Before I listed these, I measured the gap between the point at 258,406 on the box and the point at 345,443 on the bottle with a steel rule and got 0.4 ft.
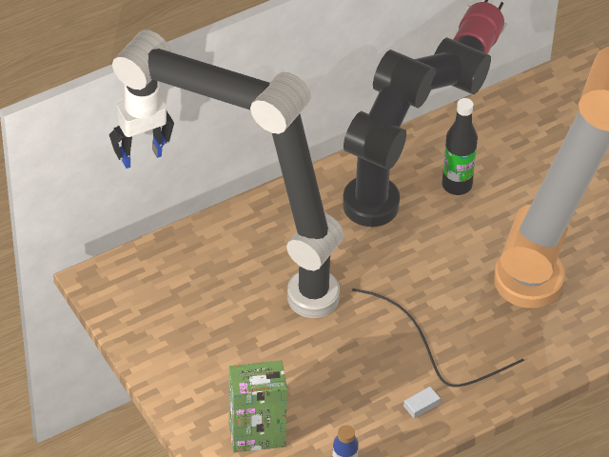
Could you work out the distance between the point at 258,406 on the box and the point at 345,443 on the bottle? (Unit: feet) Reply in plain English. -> The stated value is 0.4 ft.
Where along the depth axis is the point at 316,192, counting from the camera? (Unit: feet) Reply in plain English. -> That's 11.2 ft.
